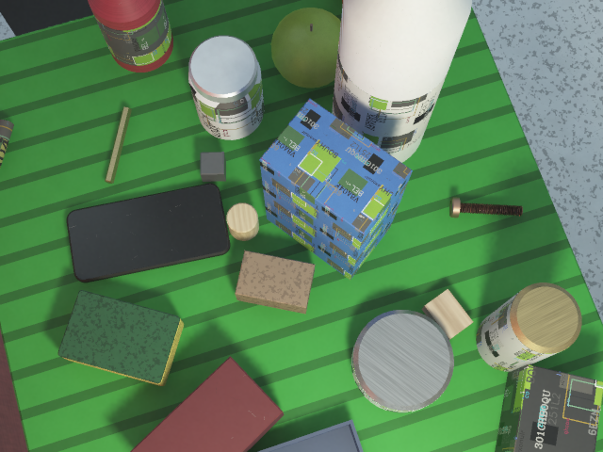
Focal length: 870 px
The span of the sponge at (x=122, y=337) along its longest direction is 0.093 meters.
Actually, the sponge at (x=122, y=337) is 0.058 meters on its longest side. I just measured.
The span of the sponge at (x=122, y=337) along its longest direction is 0.058 meters.
